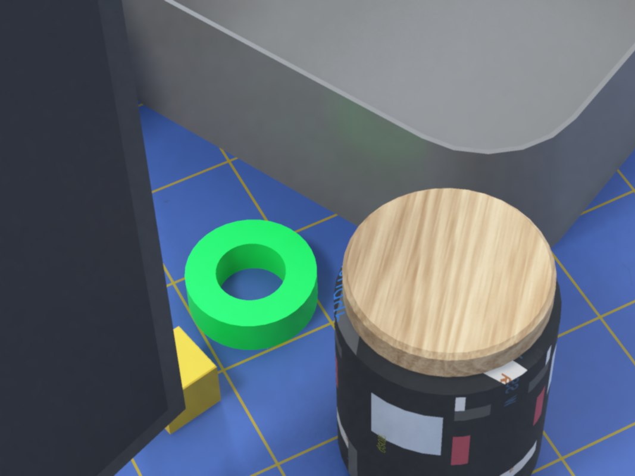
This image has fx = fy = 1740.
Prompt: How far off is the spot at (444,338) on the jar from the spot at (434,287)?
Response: About 0.023 meters apart.

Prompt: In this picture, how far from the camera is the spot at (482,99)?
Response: 0.87 meters.

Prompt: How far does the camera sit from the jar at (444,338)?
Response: The depth is 0.636 meters.

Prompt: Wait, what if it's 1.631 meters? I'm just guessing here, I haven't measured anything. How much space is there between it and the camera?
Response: The camera is 0.636 meters from the jar at (444,338).

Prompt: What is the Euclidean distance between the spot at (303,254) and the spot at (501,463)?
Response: About 0.15 meters, straight-line.

